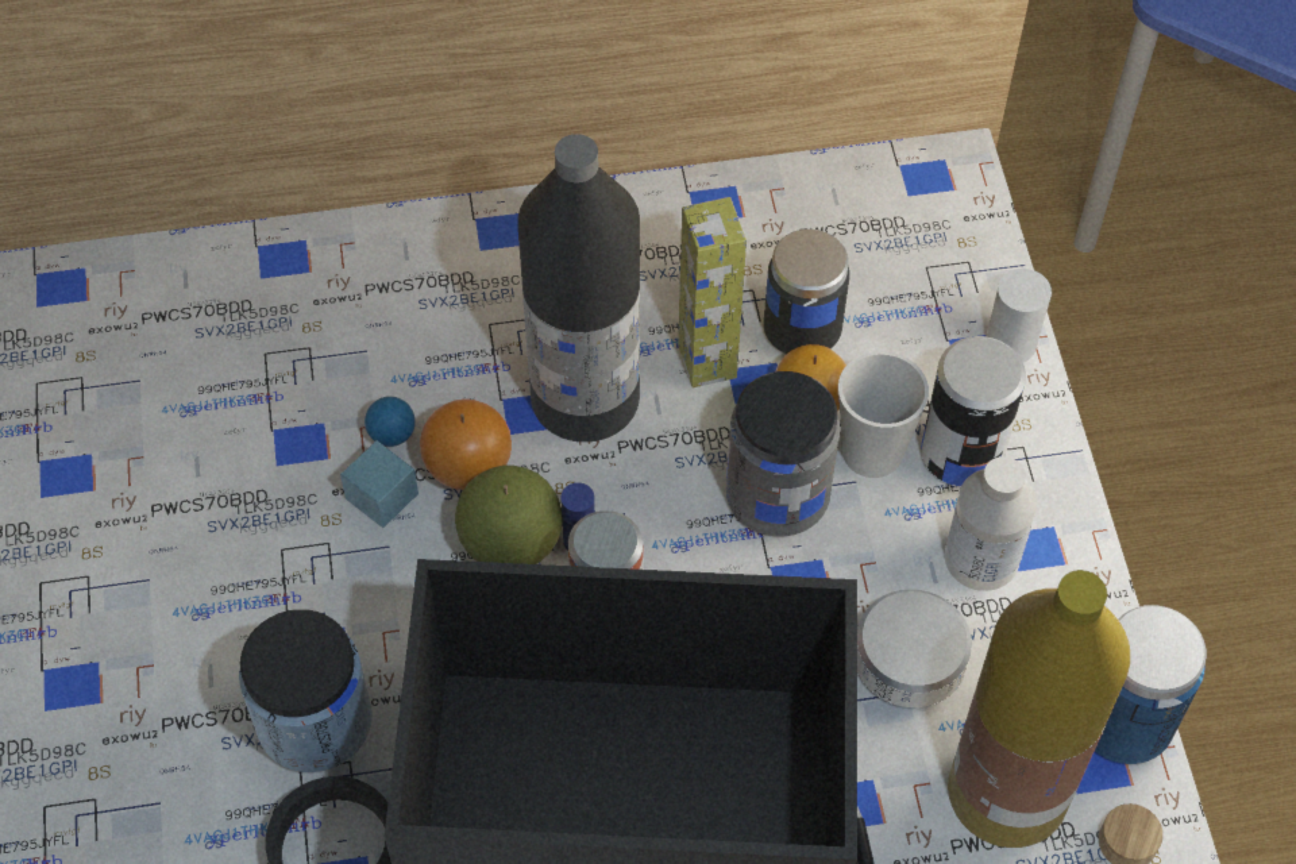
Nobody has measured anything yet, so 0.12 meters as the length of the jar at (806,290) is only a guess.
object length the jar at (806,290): 0.09 meters
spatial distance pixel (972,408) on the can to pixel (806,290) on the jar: 0.17 meters
